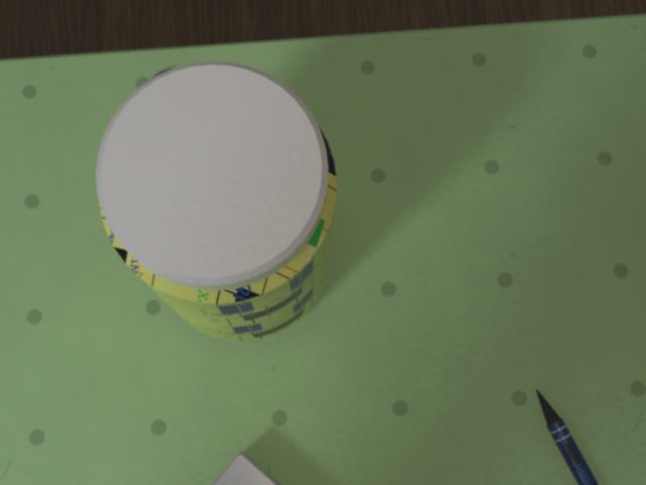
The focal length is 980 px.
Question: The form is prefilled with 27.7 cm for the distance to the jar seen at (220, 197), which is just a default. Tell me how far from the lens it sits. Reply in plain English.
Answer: Looks like 29.9 cm.

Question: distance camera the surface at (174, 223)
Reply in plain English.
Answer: 29.7 cm, roughly.

